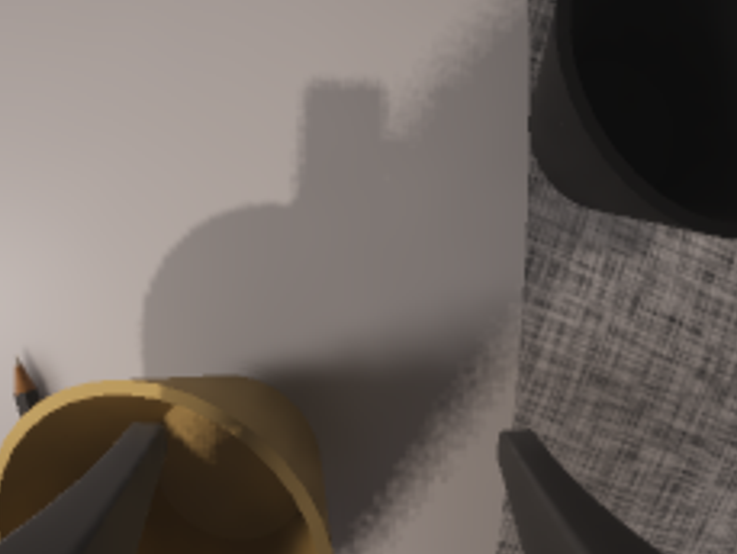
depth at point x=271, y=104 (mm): 186
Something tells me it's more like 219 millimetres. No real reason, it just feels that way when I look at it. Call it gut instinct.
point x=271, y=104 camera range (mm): 186
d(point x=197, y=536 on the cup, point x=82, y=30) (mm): 178
